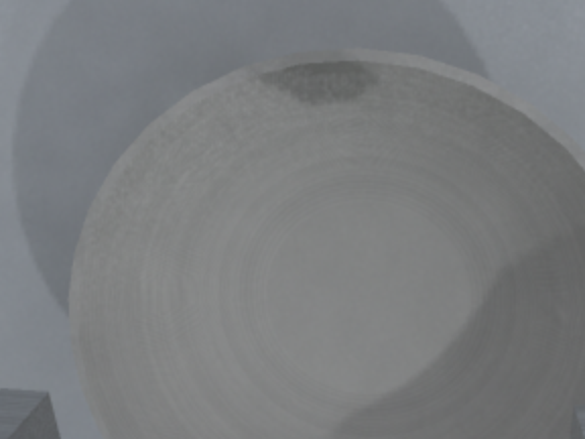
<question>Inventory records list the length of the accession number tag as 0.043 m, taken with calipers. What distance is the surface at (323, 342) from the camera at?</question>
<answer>About 0.246 m</answer>
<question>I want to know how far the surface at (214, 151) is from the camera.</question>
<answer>About 0.212 m</answer>
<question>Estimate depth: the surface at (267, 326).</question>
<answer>About 0.248 m</answer>
